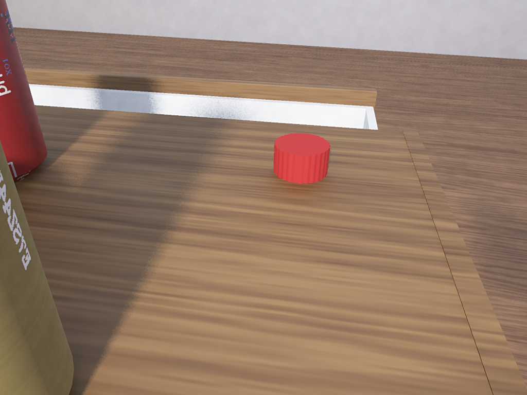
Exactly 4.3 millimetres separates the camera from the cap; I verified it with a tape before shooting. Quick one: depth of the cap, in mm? It looks closer to 234 millimetres, so I'd double-check that 4.3 millimetres.
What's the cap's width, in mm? 32 millimetres
